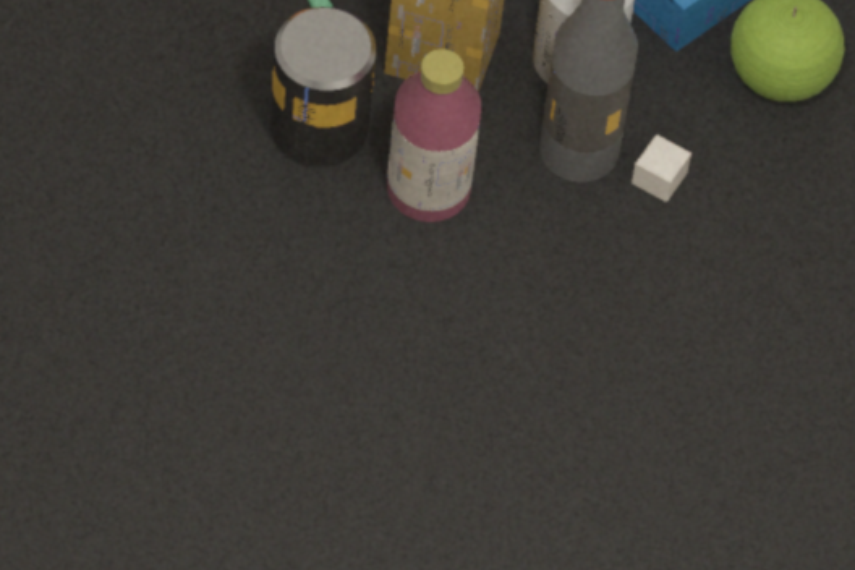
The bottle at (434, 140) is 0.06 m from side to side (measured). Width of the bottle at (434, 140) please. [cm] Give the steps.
Real size ≈ 6.0 cm (your figure)
There's nothing to calculate: the width is 6.0 cm.
